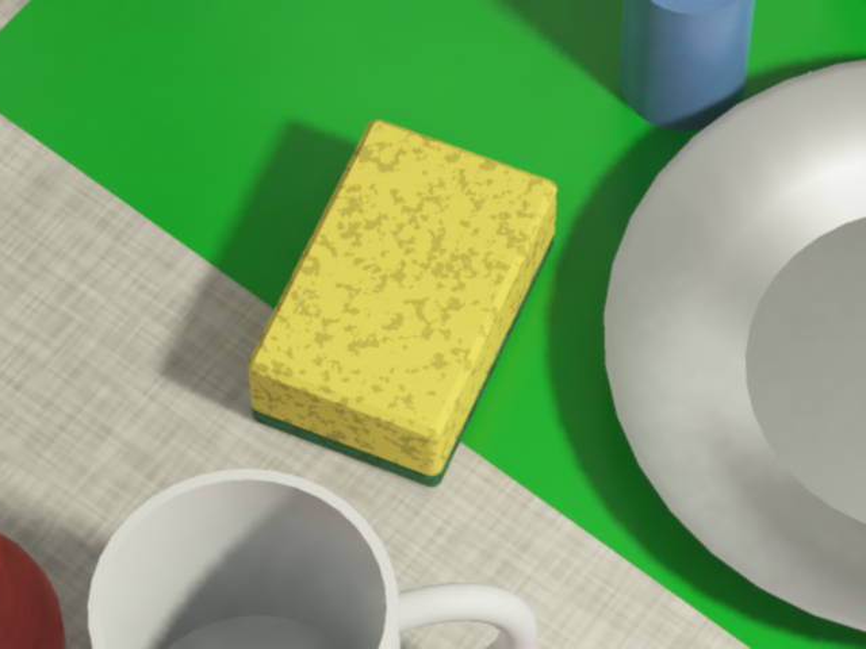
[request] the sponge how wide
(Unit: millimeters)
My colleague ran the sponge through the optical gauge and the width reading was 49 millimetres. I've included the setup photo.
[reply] 49 millimetres
